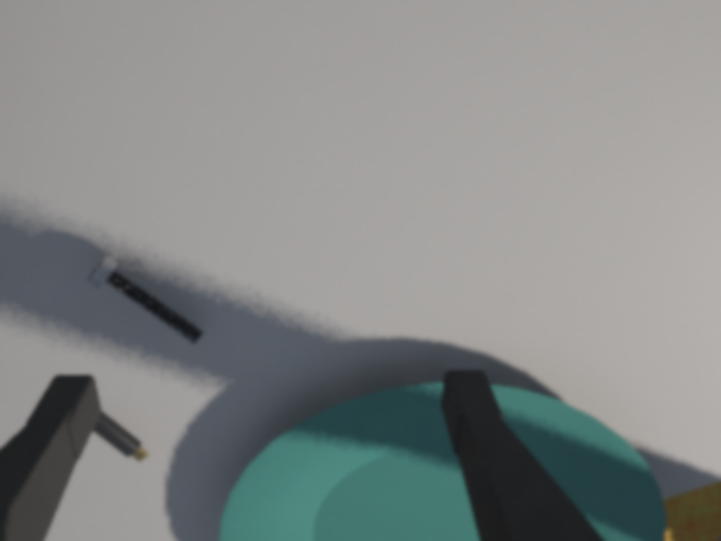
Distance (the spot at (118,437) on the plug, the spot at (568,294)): 9.1 inches.
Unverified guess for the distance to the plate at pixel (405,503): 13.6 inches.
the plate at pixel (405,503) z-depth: 13.3 inches.
